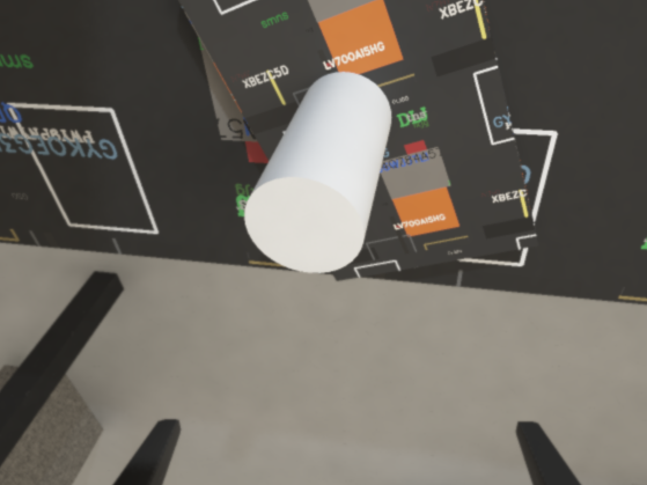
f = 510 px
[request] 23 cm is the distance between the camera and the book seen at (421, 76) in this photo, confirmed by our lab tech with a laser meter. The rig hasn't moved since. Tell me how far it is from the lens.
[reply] 23 cm
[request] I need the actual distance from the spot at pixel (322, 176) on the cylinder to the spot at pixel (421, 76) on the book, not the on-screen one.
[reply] 8.9 cm
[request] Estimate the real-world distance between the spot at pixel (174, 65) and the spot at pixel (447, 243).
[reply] 17.4 cm
